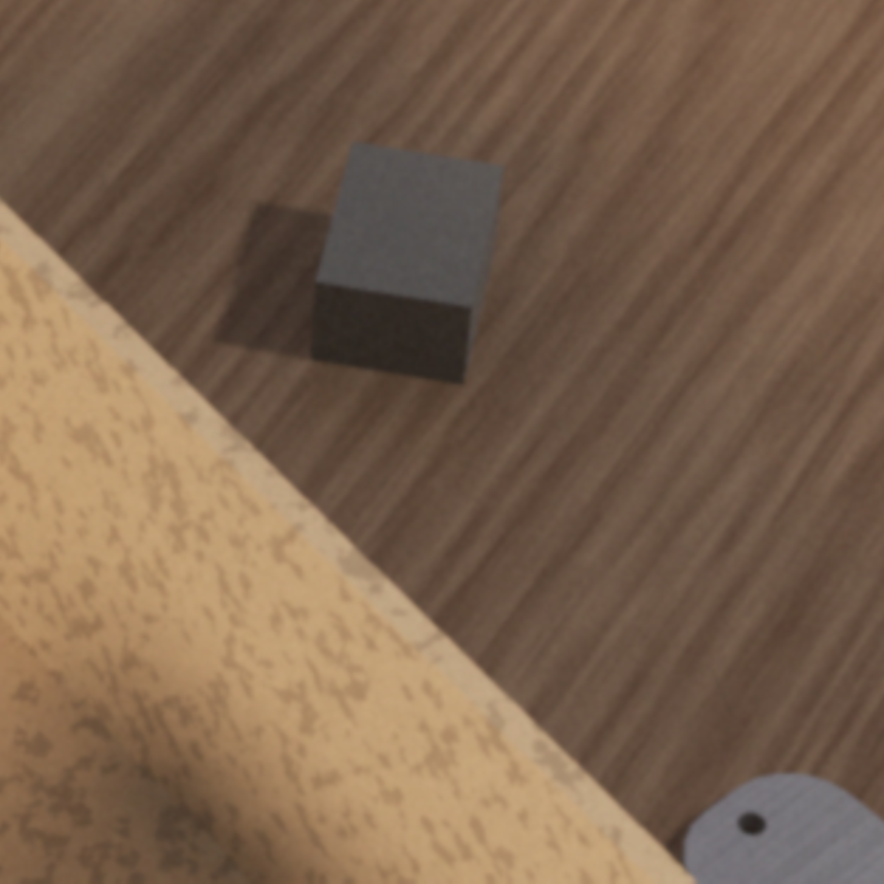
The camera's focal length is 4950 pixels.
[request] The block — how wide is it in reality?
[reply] About 24 millimeters
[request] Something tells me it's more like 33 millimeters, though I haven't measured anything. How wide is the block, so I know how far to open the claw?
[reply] About 24 millimeters
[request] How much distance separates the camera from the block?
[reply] About 719 millimeters
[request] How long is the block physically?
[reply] About 35 millimeters
